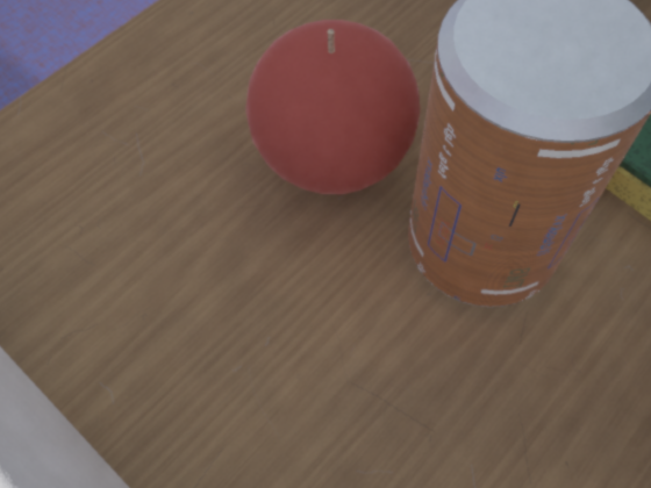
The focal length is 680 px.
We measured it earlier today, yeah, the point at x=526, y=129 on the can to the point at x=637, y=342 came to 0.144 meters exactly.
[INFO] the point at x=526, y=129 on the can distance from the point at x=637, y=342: 0.144 meters
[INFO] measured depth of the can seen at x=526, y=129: 0.188 meters
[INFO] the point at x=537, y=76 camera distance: 0.193 meters
